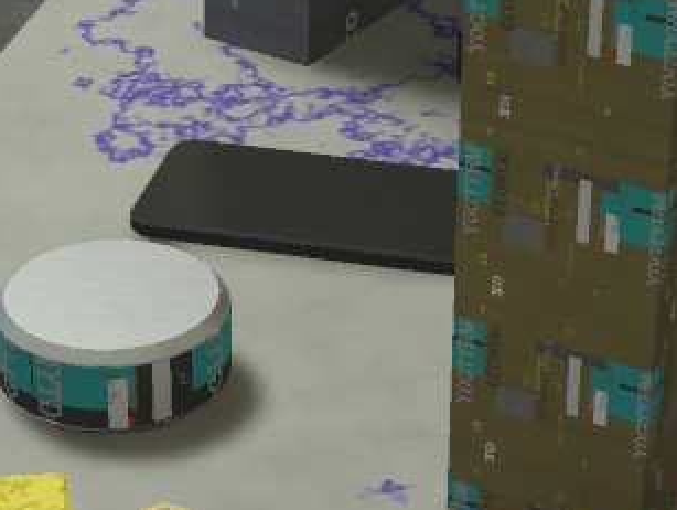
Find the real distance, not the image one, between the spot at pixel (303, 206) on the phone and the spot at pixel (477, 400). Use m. Approx. 0.214m.
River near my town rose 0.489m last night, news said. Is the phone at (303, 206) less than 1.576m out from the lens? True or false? True.
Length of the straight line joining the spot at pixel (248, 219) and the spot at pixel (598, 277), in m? Approx. 0.259m.
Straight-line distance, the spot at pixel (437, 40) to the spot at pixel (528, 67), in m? Approx. 0.419m.
